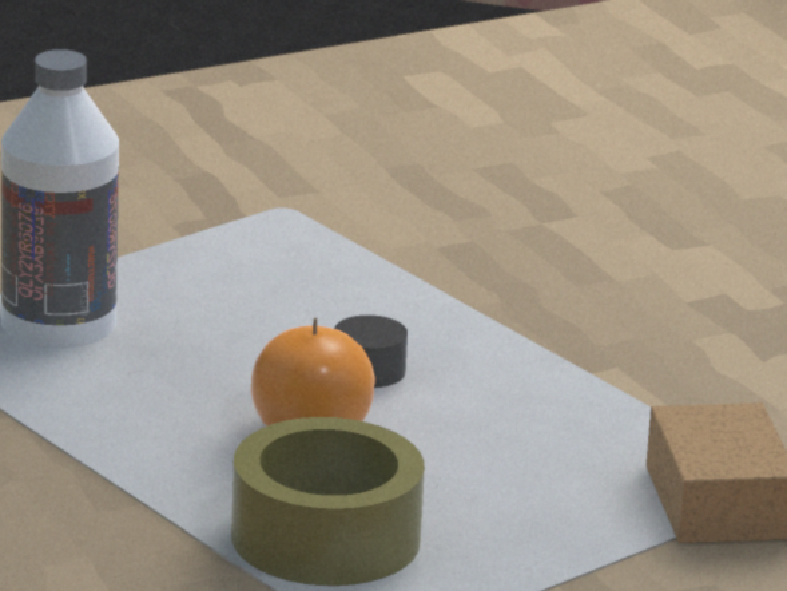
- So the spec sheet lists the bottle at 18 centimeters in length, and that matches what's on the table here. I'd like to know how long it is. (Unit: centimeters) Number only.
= 18
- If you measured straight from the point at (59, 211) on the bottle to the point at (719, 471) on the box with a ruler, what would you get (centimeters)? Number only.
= 43
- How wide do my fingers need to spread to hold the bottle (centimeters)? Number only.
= 7
